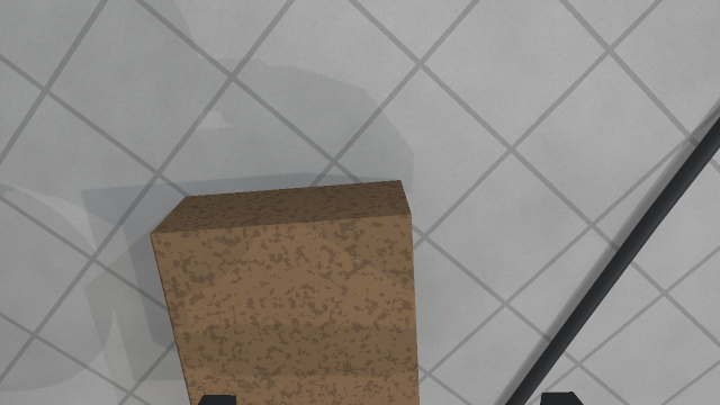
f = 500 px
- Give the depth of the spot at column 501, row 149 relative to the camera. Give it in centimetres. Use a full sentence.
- Along the camera's viewing axis, the spot at column 501, row 149 is 15.7 cm out.
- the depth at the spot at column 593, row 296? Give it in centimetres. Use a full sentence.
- The z-distance from the camera to the spot at column 593, row 296 is 17.1 cm.
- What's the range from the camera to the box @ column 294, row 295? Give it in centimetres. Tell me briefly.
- The depth of the box @ column 294, row 295 is 13.7 cm.
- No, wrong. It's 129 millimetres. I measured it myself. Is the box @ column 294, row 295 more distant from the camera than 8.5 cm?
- Yes.
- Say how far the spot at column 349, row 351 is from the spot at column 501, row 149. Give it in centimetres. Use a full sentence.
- Measured point to point, the spot at column 349, row 351 and the spot at column 501, row 149 are 7.3 cm apart.
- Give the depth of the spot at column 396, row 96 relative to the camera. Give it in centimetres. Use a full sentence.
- The distance between the lens and the spot at column 396, row 96 is 14.2 cm.
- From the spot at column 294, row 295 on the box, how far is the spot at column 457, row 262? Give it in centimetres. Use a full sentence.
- Between the spot at column 294, row 295 on the box and the spot at column 457, row 262, the distance is 5.8 cm.
